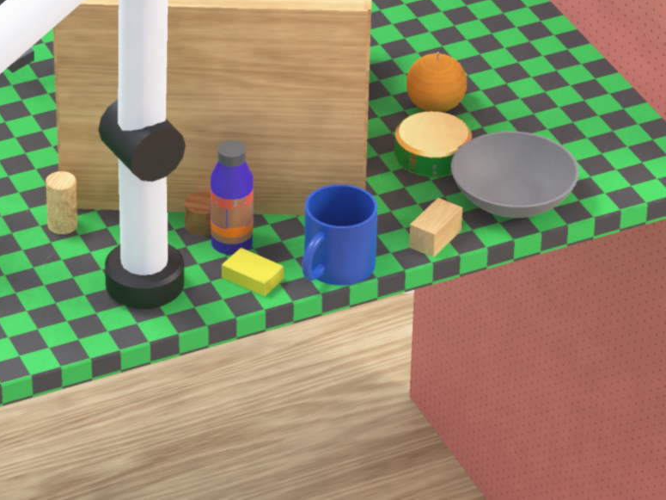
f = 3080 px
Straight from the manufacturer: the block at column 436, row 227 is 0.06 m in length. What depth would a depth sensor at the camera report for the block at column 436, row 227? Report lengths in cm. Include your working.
Physical size = 6.0 cm (given)
Opposite edges: (413, 249), (457, 206)
Size in pixels = sqrt((457 - 413)^2 + (249 - 206)^2) = 62 px
Depth = focal length * physical size / size in pixels = 3080 * 6.0 / 62 = 298.1 cm
